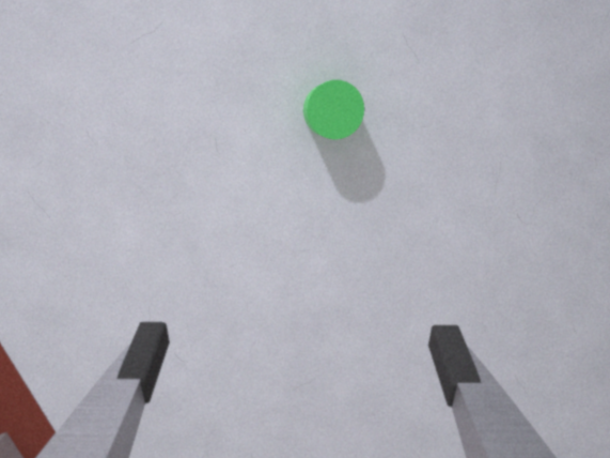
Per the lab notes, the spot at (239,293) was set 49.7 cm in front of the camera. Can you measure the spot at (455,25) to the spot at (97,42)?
Approx. 33.1 cm

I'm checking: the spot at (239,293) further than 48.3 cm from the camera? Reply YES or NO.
YES

